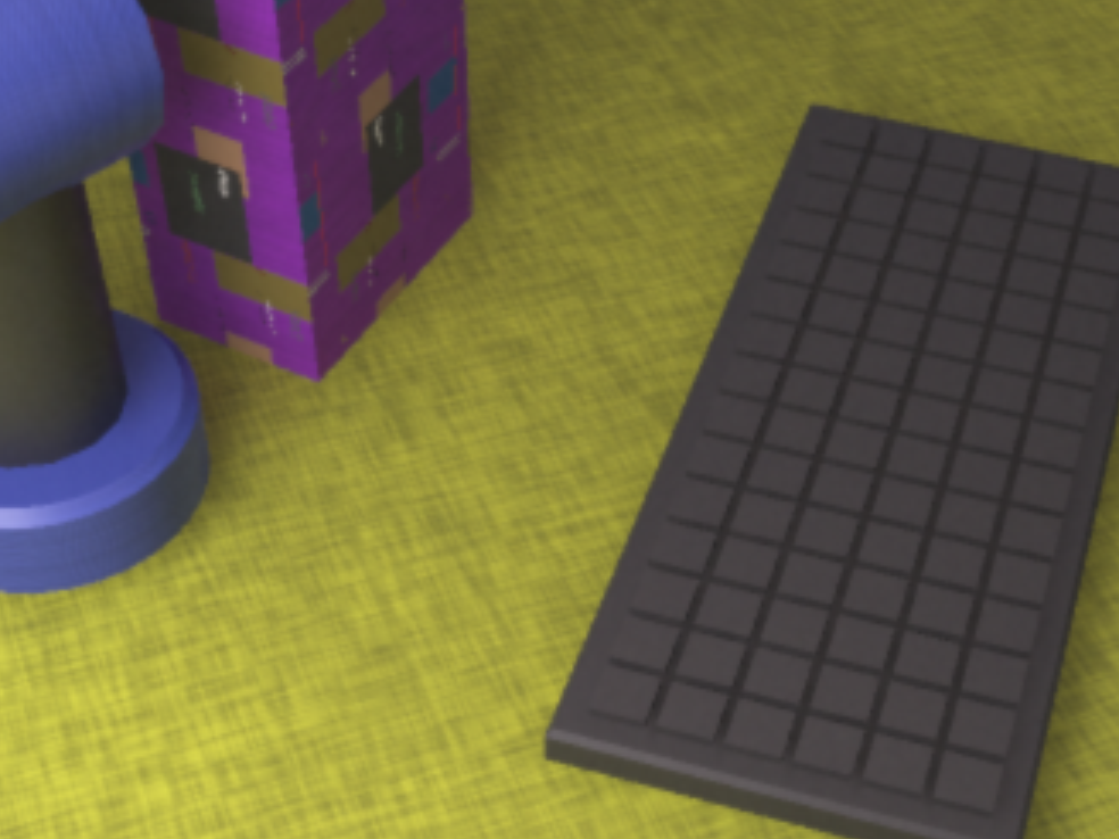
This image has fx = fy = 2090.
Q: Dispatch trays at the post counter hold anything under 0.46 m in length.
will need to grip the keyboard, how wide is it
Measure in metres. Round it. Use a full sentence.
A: The keyboard has a width of 0.13 m.
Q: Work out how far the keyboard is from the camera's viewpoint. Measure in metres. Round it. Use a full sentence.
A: Along the camera's viewing axis, the keyboard is 0.62 m out.
